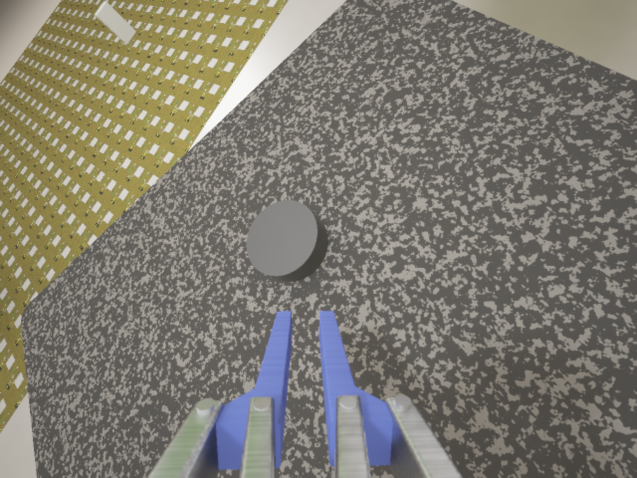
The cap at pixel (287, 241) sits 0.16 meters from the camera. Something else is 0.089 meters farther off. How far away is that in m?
That would be 0.249 meters.
